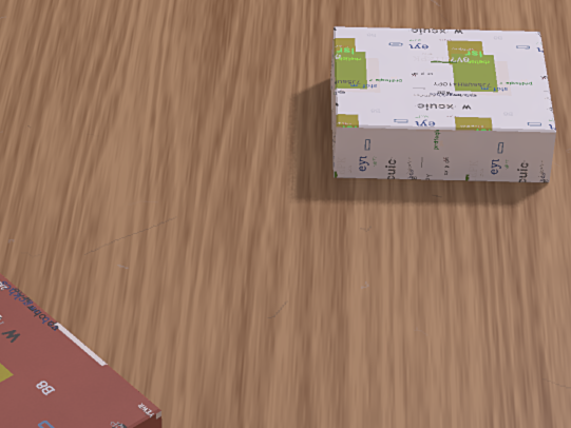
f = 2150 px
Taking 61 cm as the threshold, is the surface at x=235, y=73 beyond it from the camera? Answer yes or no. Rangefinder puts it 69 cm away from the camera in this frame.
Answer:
Yes.
